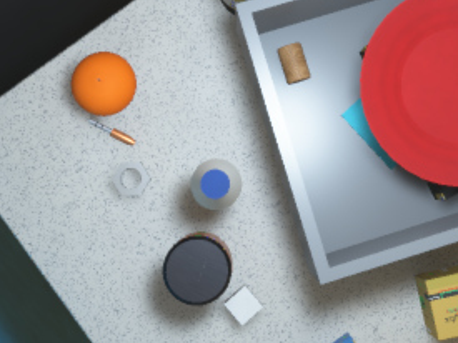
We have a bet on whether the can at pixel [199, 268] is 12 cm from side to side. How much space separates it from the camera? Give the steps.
Actual span ≈ 7.5 cm
Endpoints: (173, 294), (223, 244)
Span in the image = √((223 − 173)² + (294 − 244)²) = 71 px
Focal length ≈ 980 px
Distance = focal length × actual span ÷ span in the image = 980 × 7.5 ÷ 71 = 103.5 cm
